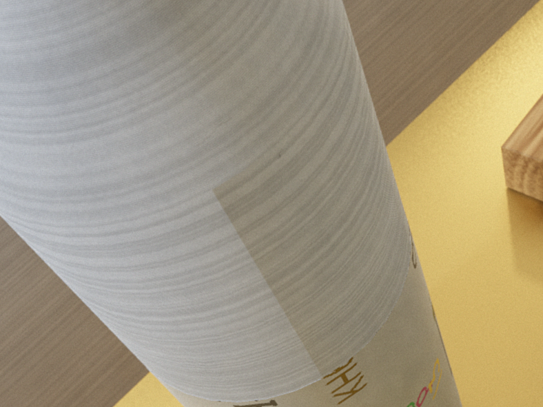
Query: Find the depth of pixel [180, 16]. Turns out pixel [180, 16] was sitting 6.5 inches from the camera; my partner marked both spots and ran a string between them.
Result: 6.5 inches
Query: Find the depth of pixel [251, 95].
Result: about 6.8 inches
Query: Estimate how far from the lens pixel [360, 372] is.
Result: about 10.1 inches
